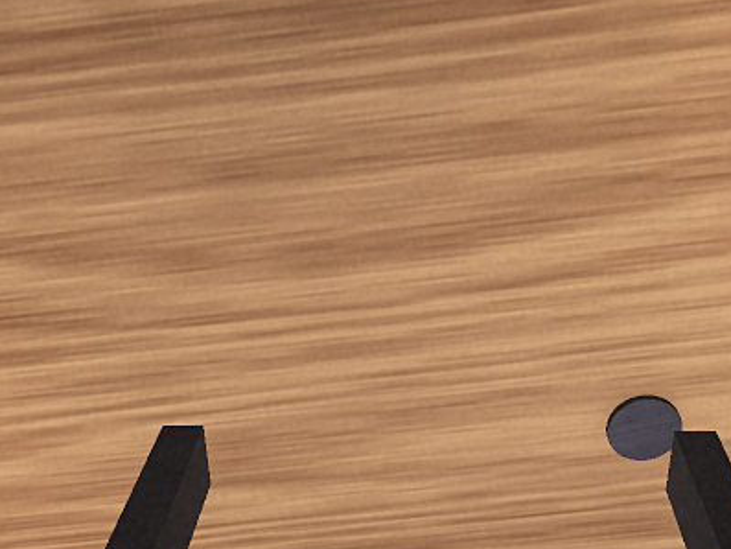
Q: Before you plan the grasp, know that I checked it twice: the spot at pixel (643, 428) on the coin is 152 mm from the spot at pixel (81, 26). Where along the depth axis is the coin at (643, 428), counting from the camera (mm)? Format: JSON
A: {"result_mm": 207}
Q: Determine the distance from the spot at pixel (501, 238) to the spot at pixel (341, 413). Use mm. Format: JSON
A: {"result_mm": 58}
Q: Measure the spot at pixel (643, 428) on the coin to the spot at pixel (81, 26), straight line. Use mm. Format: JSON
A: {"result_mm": 152}
